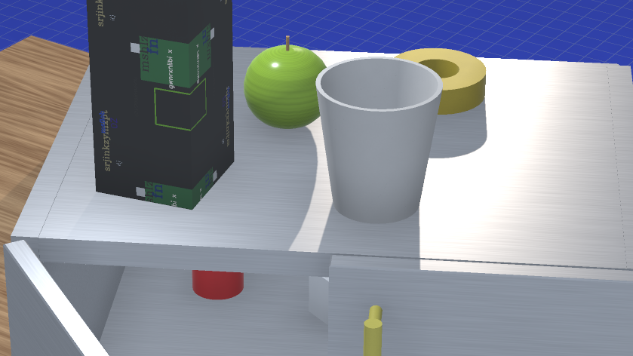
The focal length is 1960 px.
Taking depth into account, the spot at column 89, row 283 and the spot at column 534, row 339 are 349 millimetres apart.
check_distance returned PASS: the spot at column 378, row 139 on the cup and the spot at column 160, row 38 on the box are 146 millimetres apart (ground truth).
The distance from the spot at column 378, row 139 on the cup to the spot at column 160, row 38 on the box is 146 millimetres.
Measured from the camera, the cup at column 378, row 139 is 1187 millimetres away.
